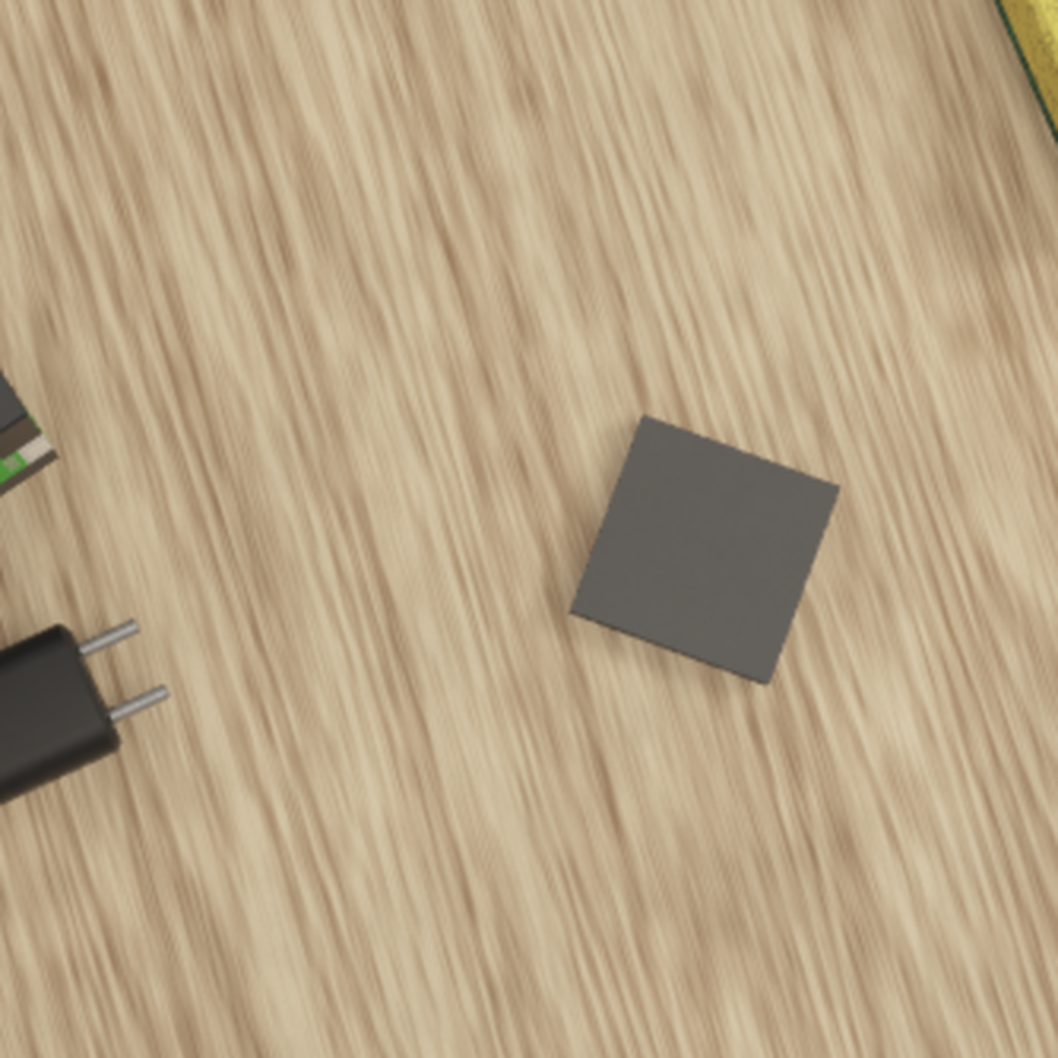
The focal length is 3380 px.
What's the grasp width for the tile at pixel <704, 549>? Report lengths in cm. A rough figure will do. Looks like 5cm.
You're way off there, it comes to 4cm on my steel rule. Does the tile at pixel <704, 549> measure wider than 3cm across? Yes
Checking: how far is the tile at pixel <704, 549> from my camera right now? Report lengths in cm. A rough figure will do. 65cm from the camera.
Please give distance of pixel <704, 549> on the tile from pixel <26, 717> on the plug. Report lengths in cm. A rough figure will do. It comes to 13cm.
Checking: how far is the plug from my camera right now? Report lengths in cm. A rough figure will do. 64cm.
